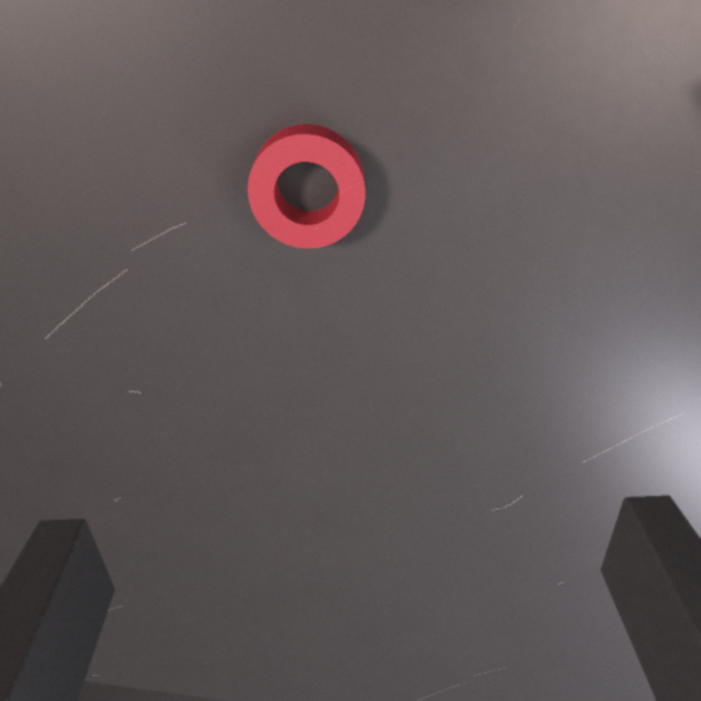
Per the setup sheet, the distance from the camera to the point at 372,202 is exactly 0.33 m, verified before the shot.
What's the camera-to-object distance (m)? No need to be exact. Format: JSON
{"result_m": 0.33}

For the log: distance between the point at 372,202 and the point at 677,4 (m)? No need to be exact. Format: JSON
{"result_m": 0.17}

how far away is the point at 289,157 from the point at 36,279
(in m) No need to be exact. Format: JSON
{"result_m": 0.17}

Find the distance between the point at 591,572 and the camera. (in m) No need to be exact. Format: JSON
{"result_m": 0.52}

